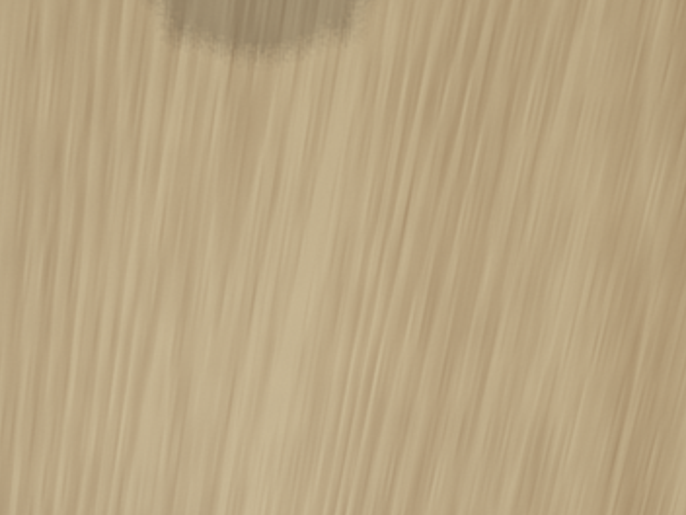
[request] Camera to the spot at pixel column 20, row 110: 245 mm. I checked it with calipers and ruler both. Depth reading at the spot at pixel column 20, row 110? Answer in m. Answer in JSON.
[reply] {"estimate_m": 0.245}
